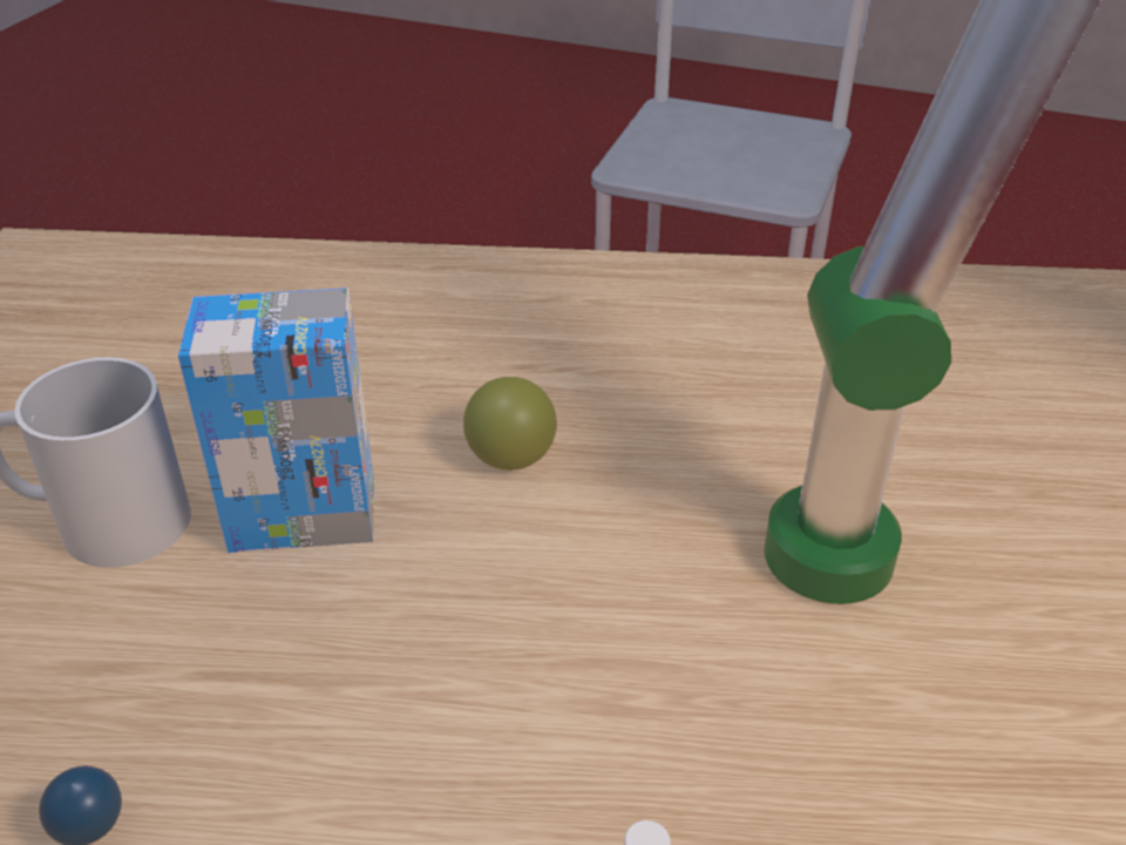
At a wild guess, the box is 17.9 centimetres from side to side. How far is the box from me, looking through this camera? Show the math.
Actual size ≈ 10.0 cm
Endpoints: (197, 430), (364, 408)
Apparent size = √((364 - 197)² + (430 - 408)²) = 168 px
Focal length ≈ 1160 px
Depth = focal length × actual size / apparent size = 1160 × 10.0 / 168 = 69.0 cm
